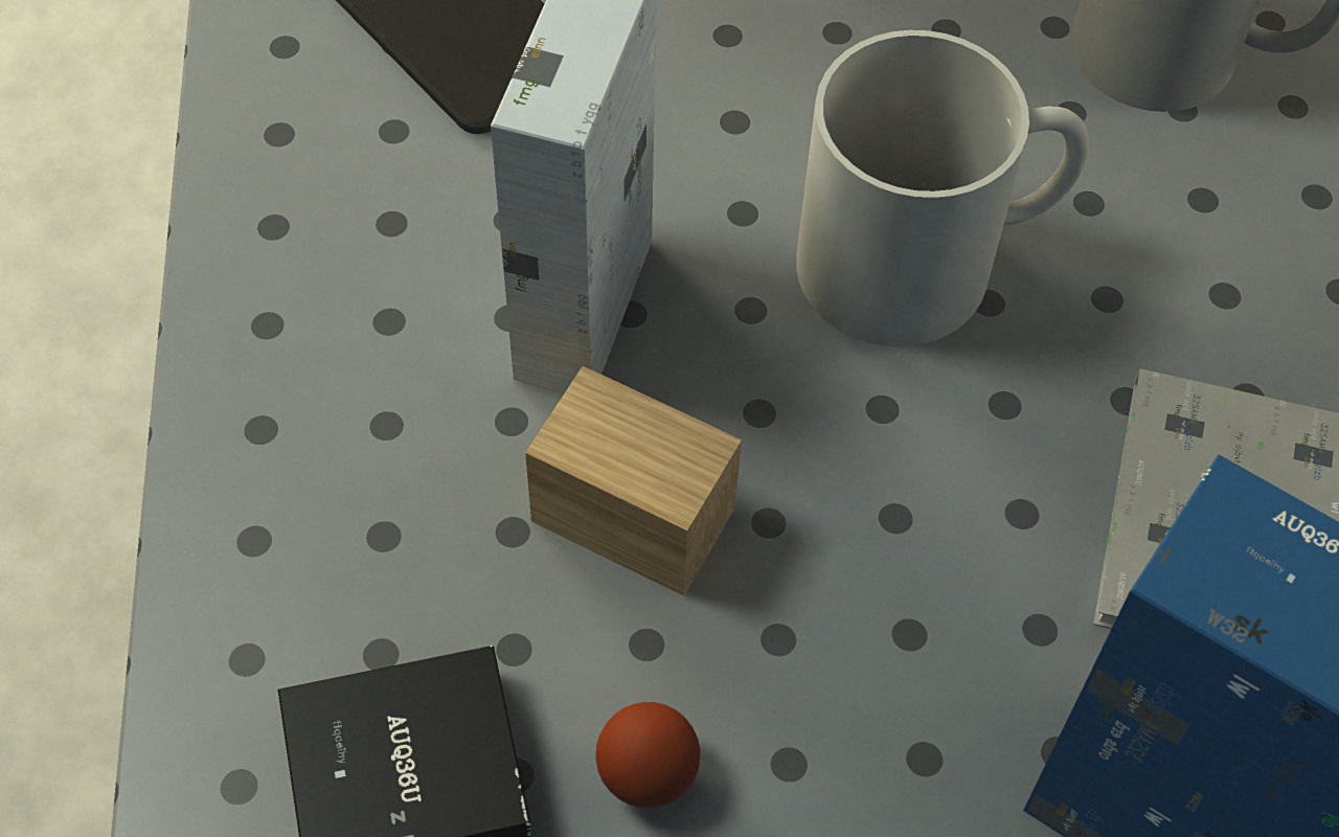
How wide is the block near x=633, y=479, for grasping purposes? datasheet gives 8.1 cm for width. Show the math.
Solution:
True size = 8.1 cm, as given
Answer: 8.1 cm
